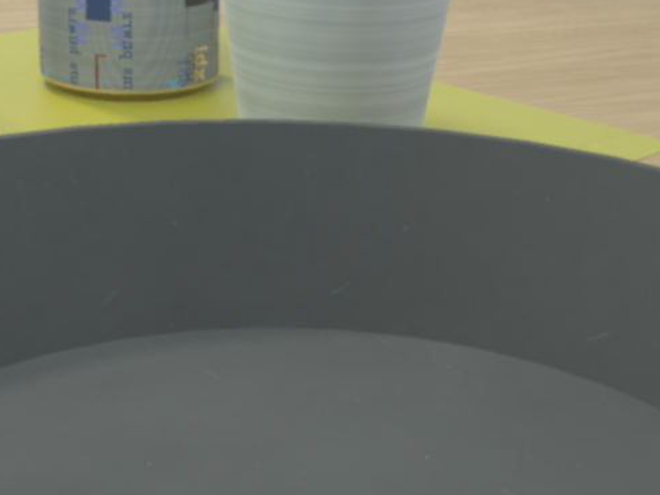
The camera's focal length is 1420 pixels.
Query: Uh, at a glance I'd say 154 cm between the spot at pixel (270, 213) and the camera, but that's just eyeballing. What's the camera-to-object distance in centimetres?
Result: The camera is separated from the spot at pixel (270, 213) by 32.5 cm.
